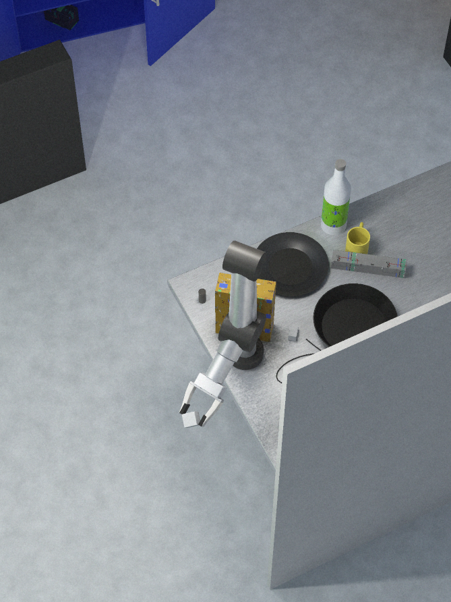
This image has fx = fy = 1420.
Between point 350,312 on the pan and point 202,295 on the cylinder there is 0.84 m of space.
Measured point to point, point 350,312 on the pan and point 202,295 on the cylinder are 0.84 m apart.
